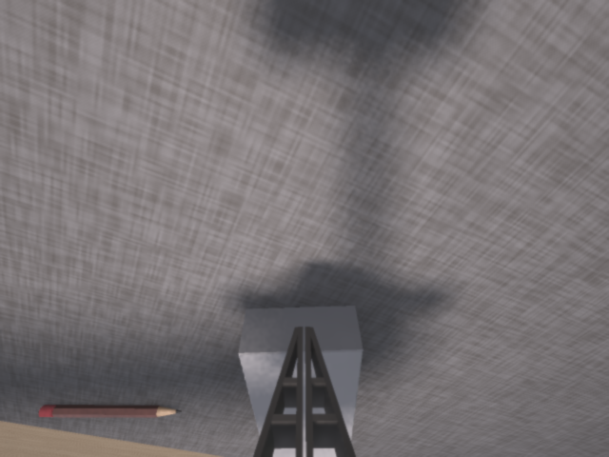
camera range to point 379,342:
0.24 metres.
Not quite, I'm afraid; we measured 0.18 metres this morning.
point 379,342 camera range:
0.18 metres.
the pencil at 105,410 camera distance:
0.21 metres.
